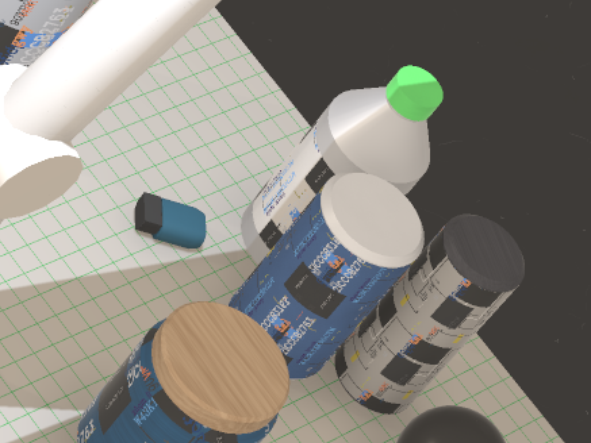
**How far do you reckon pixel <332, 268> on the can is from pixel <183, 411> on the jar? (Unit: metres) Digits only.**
0.15

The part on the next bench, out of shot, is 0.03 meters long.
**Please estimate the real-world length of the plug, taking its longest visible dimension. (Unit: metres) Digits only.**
0.04

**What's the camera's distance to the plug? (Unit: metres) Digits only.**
2.07

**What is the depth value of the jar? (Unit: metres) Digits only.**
1.88

